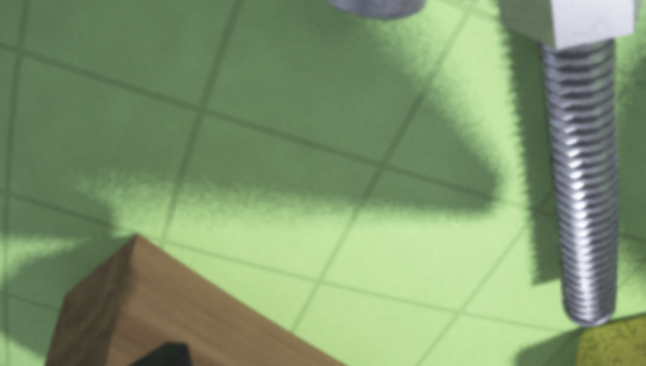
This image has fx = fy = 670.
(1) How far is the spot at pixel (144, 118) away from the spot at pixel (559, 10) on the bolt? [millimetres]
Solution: 69mm or so.
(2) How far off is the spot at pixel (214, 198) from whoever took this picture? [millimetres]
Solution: That's 123mm.
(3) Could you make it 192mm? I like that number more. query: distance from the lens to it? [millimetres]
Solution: Close to 123mm.
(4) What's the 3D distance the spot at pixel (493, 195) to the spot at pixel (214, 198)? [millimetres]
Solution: Somewhere around 52mm.
